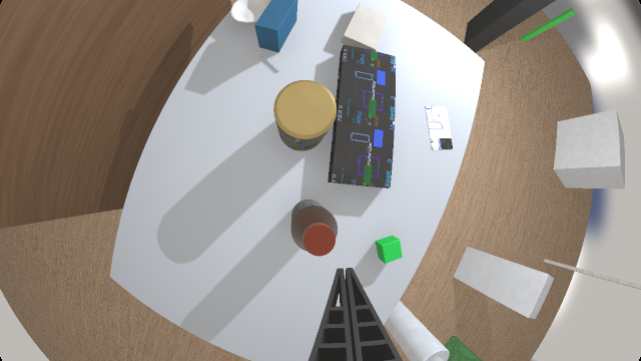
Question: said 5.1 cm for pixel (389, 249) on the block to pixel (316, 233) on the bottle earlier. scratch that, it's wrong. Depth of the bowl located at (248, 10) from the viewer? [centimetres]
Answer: 34.5 cm.

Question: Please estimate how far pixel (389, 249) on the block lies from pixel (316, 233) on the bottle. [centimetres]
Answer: 19 cm.

